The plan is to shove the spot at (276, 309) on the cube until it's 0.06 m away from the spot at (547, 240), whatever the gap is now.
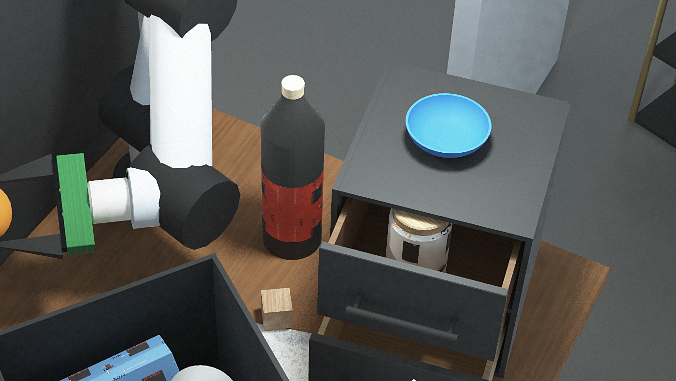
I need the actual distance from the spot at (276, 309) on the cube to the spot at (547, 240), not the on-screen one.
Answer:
Straight line: 1.15 m.
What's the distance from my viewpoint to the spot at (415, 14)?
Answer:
Roughly 3.33 m.
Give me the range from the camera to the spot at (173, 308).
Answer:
It's about 1.67 m away.
